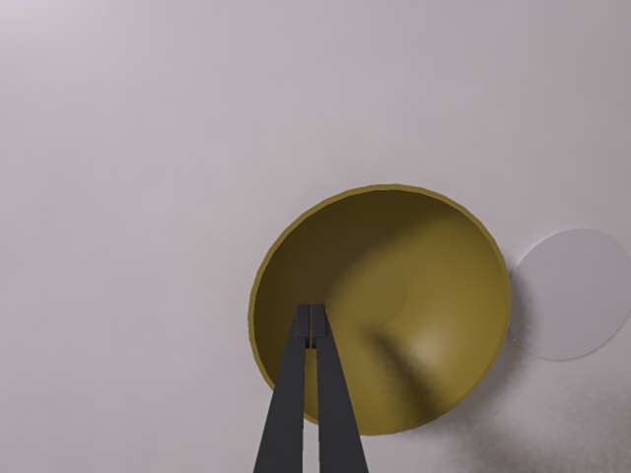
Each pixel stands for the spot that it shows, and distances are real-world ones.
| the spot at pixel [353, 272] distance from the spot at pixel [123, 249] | 5.9 inches |
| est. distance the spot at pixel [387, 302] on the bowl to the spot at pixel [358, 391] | 2.5 inches |
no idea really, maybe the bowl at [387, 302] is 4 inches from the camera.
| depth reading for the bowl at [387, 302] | 9.6 inches |
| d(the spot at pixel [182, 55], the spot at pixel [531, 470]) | 15.9 inches |
